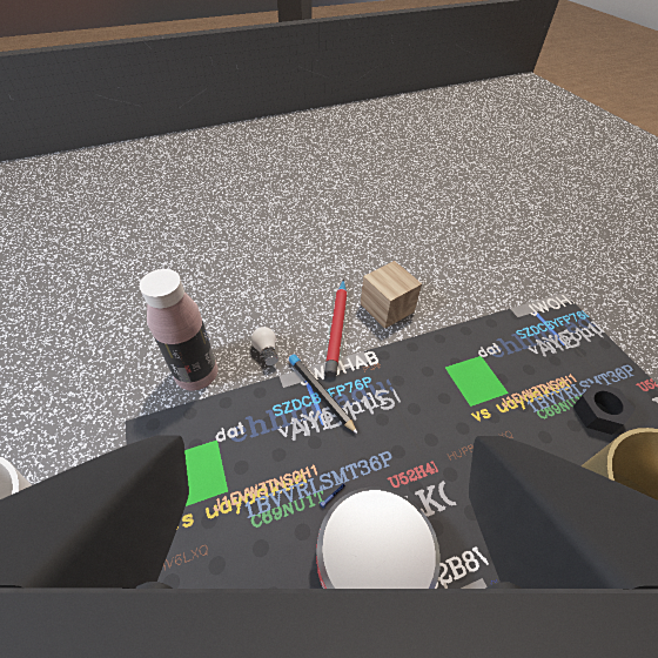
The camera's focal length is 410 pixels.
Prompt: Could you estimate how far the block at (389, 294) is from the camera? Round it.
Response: 43cm

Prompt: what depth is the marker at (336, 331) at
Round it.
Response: 43cm

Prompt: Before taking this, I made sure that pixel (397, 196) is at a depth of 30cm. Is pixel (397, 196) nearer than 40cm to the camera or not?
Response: yes

